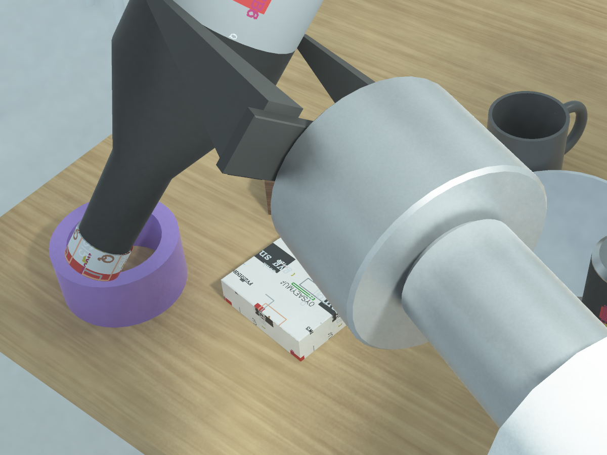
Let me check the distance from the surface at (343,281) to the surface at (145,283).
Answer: About 0.46m.
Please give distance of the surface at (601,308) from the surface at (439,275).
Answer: Estimated: 0.355m.
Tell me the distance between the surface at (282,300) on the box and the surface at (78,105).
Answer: Just about 1.874m.
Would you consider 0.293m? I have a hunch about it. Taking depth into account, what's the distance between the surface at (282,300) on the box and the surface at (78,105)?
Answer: Looks like 1.874m.
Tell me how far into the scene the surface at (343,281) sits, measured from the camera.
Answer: The surface at (343,281) sits about 0.321m away.
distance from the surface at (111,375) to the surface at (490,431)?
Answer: approx 0.285m
